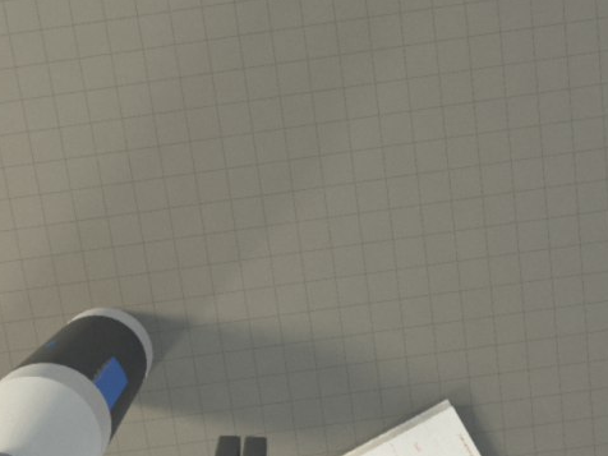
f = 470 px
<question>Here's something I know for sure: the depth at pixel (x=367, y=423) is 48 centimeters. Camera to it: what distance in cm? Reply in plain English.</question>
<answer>48 centimeters from the camera.</answer>
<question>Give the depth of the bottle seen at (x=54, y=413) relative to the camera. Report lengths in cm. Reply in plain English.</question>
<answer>The camera is 30 centimeters from the bottle seen at (x=54, y=413).</answer>
